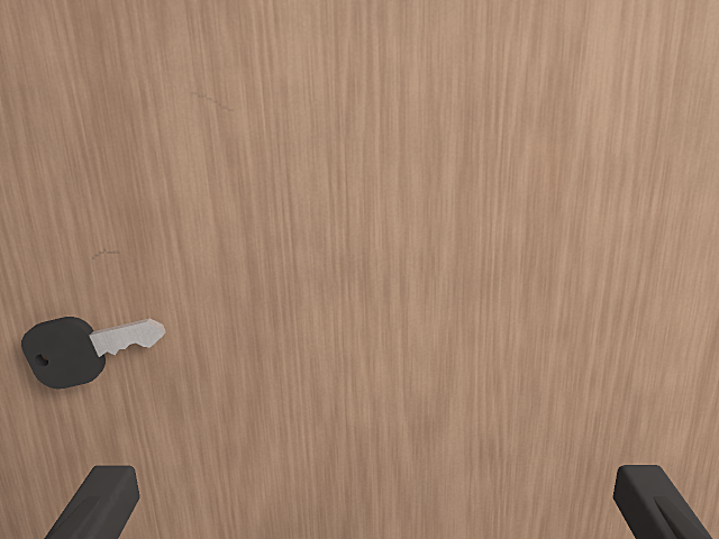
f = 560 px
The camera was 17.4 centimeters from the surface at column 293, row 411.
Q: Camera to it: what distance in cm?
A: 17.4
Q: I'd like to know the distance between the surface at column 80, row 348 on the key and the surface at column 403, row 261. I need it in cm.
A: 9.7
